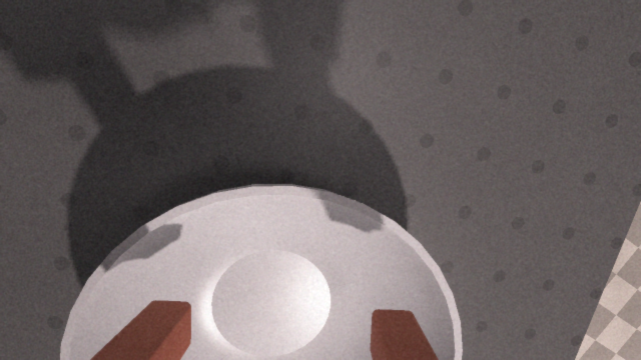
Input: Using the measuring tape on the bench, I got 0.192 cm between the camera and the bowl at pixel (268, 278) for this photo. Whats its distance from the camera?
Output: About 0.192 m, going by the photo. Is 0.192 cm a typo?
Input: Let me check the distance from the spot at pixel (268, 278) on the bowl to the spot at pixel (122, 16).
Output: It's about 0.129 m.
